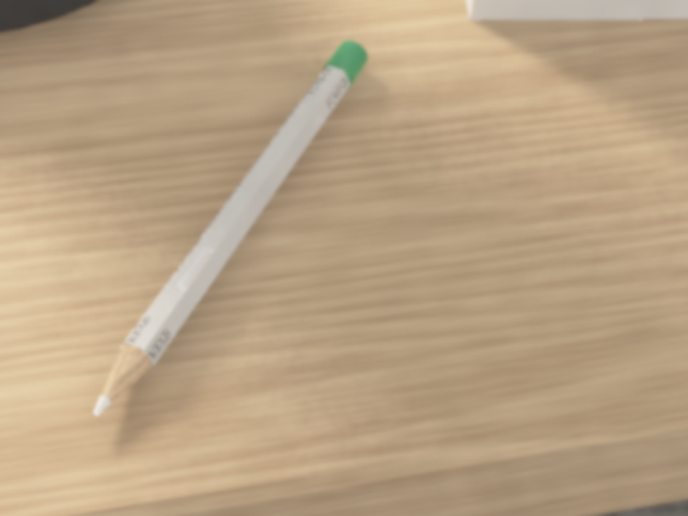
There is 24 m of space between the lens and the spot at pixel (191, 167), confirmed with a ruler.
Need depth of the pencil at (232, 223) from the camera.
22.2 cm
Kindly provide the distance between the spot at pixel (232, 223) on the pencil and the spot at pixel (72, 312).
3.4 cm
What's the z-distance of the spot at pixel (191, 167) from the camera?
It looks closer to 24.1 cm, so I'd double-check that 24 m.
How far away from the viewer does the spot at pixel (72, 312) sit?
21.6 cm
